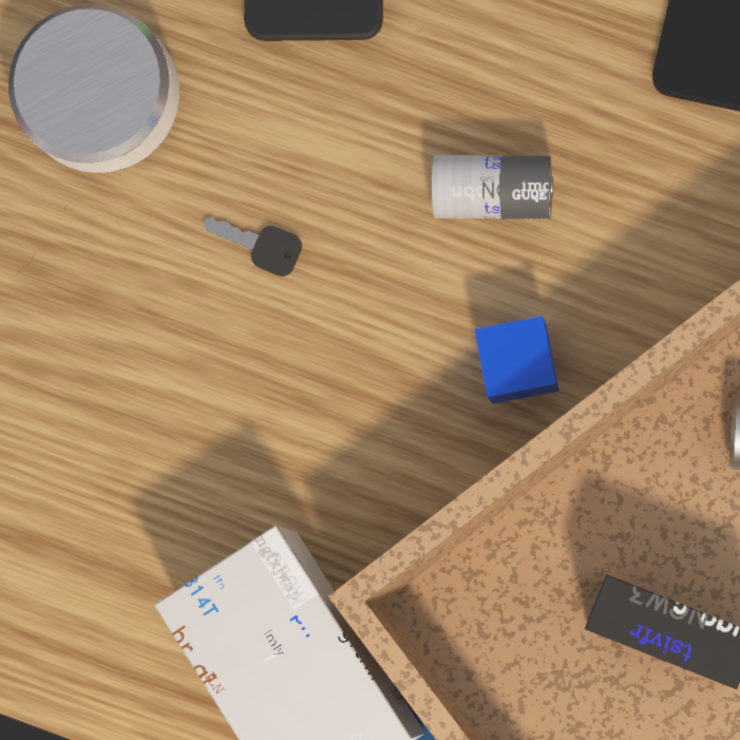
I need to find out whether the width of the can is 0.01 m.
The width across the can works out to 0.09 m.
